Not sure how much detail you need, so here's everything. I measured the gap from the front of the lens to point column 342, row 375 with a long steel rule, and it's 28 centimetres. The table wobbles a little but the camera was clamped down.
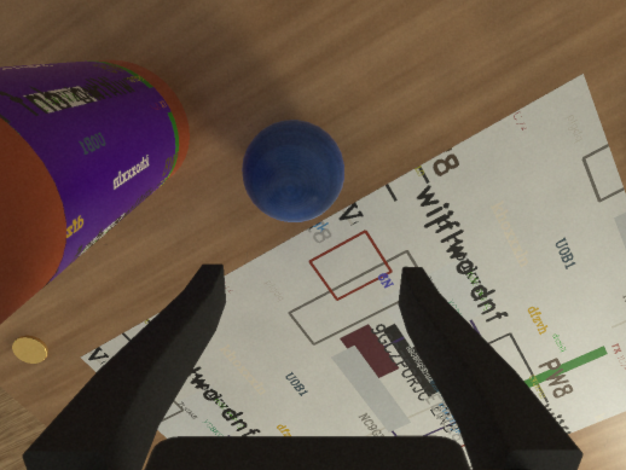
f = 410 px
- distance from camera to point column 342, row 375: 28 centimetres
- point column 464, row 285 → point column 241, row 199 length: 14.4 centimetres
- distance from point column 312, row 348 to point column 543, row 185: 17.1 centimetres
